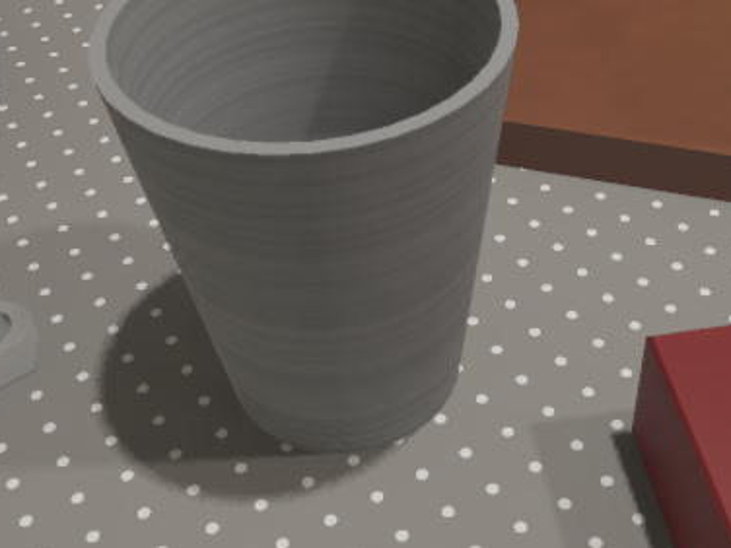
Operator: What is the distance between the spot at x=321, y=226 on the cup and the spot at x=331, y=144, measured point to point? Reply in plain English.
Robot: approx 1.7 centimetres
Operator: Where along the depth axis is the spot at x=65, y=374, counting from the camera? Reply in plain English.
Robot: 26.5 centimetres.
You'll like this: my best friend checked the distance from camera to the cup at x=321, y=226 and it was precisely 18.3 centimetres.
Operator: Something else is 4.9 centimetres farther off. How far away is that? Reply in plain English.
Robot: That comes to 23.2 centimetres.
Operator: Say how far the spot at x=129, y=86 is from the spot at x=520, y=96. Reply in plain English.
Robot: Straight line: 15.5 centimetres.
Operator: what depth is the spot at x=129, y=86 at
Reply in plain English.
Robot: It's 20.6 centimetres away.
